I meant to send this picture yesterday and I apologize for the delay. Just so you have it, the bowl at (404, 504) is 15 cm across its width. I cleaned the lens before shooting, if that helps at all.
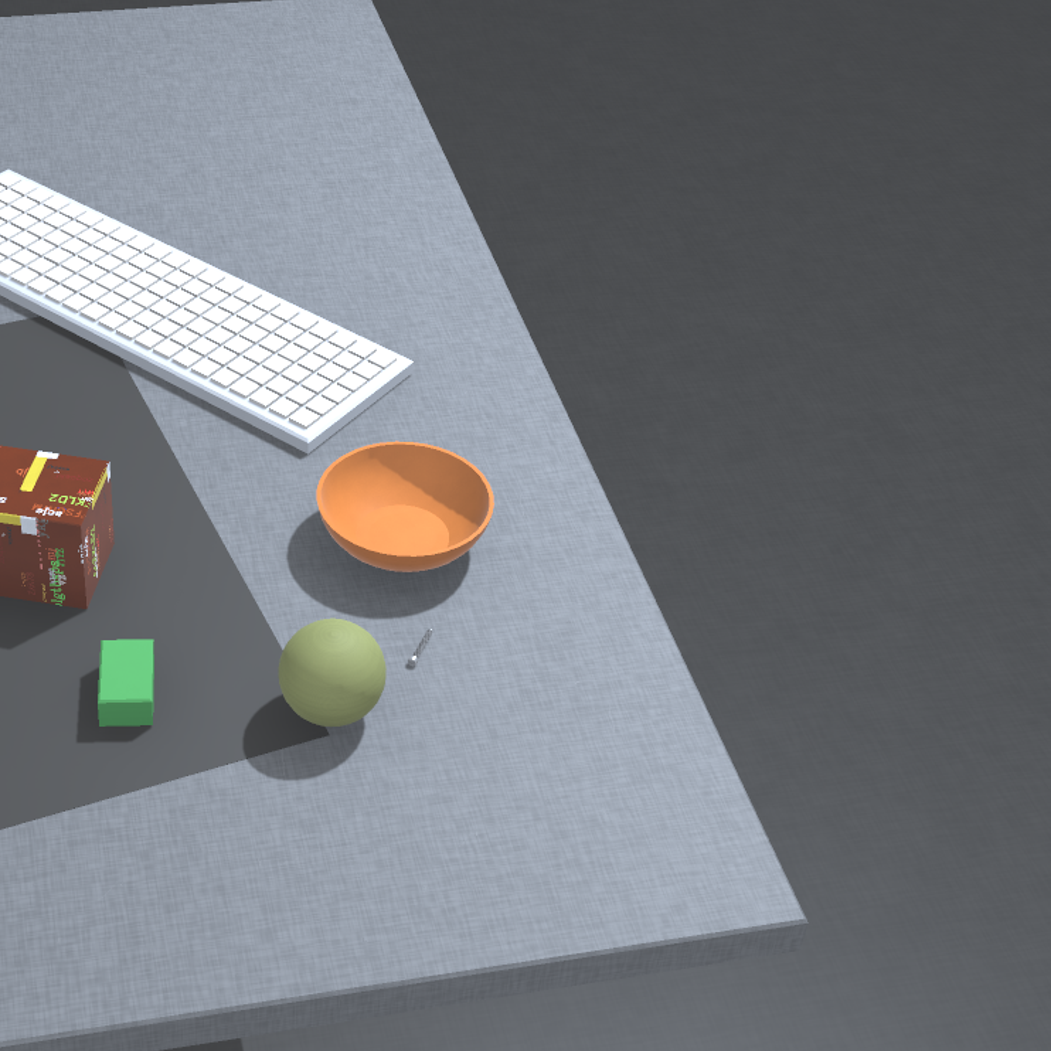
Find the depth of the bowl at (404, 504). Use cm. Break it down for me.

True size ≈ 15.0 cm (as stated)
Opposite edges: (319, 507), (493, 507)
Apparent size = 493 - 319 = 174 px
Focal length ≈ 1940 px
Depth = focal length · true size / apparent size = 1940 · 15.0 / 174 = 167.2 cm
